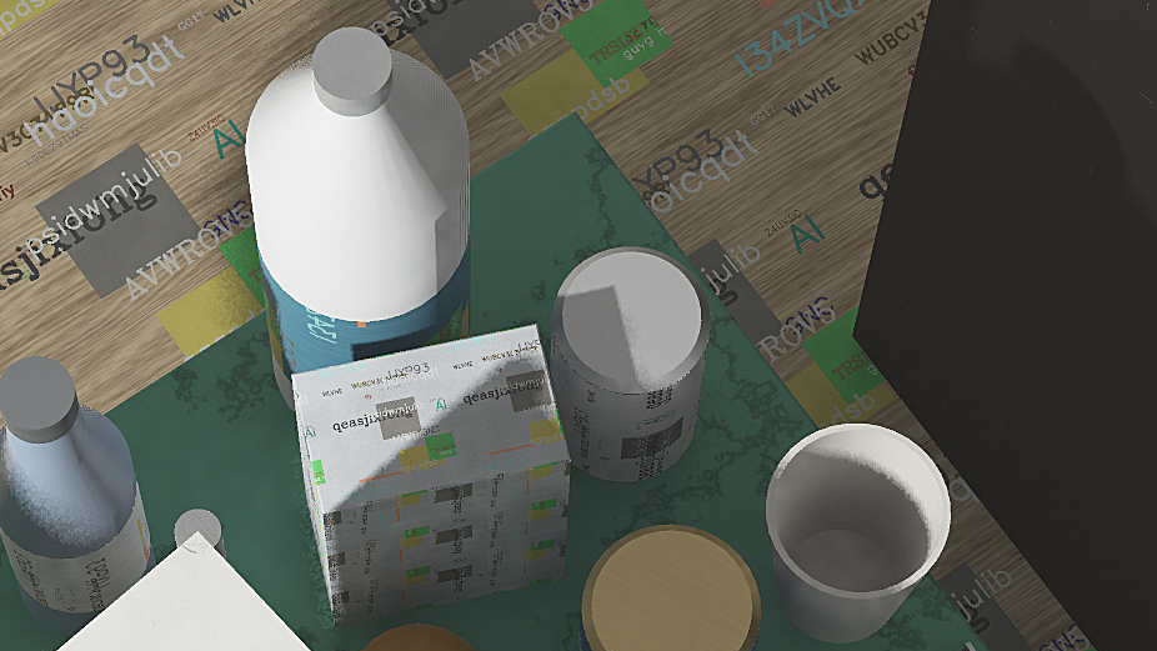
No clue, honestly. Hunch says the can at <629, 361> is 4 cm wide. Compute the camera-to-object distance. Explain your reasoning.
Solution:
Physical size ≈ 6.5 cm
Endpoints: (552, 353), (703, 375)
Size in pixels = √((703 - 552)² + (375 - 353)²) = 153 px
Focal length ≈ 4240 px
Depth = focal length · physical size / size in pixels = 4240 · 6.5 / 153 = 180.1 cm
